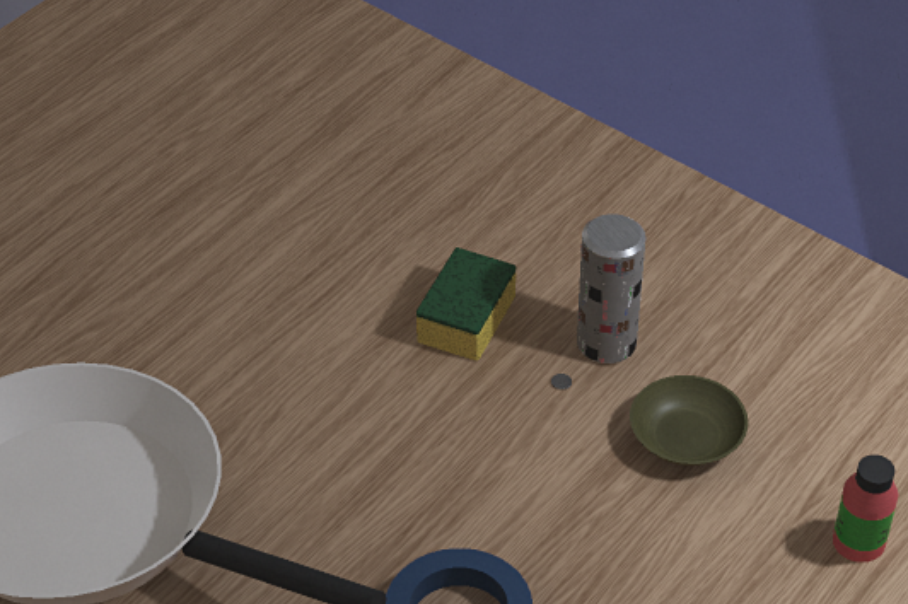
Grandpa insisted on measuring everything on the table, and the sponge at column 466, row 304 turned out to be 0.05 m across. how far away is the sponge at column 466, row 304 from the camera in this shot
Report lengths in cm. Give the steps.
True size ≈ 5.0 cm (your figure)
Endpoints: (433, 284), (498, 321)
Size in pixels = √((498 - 433)² + (321 - 284)²) = 75 px
Focal length ≈ 1990 px
Depth = focal length × true size / size in pixels = 1990 × 5.0 / 75 = 132.7 cm
